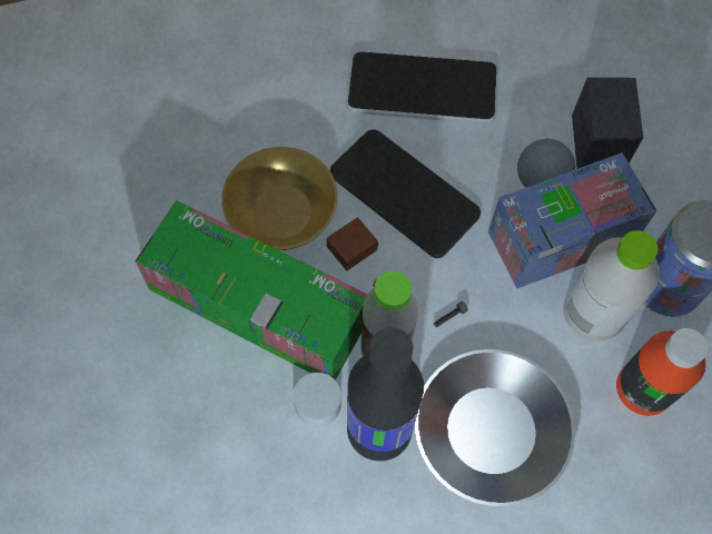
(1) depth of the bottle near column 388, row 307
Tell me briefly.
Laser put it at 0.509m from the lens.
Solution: In camera coordinates, the bottle near column 388, row 307 has a depth of 0.509m.
